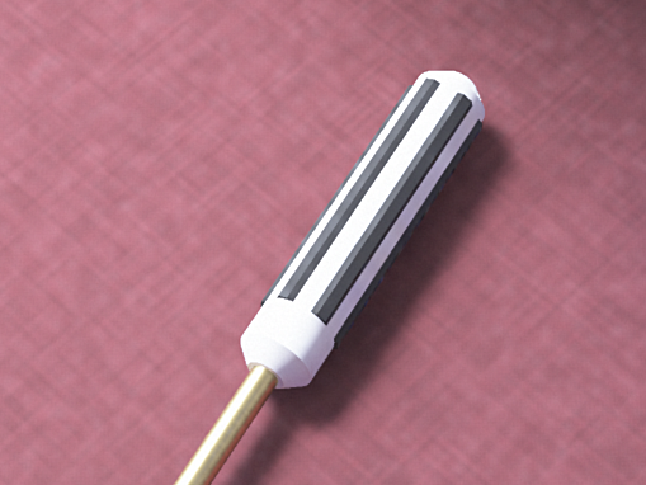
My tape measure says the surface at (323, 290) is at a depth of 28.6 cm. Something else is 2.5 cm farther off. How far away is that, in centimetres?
31.1
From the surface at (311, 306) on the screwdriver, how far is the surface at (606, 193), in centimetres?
4.2
